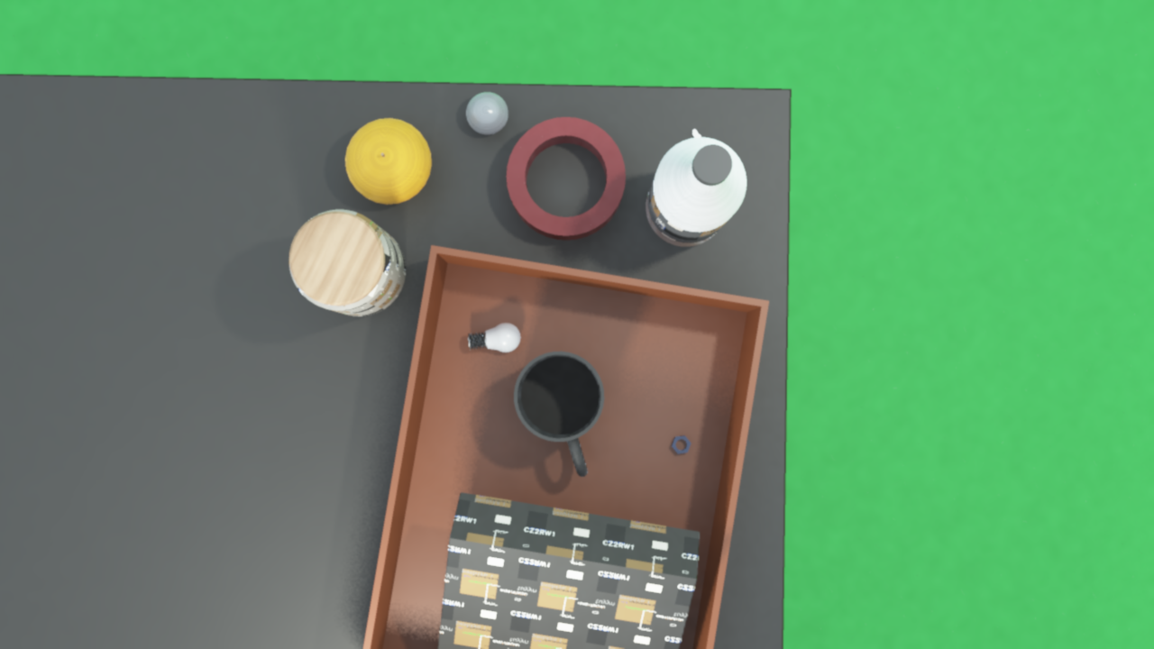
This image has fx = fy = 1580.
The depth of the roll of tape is 1.46m.
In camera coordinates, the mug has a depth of 1.49m.
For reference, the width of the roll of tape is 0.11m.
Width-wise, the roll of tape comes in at 0.11m.
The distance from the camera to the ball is 1.48m.
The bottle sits 1.28m from the camera.
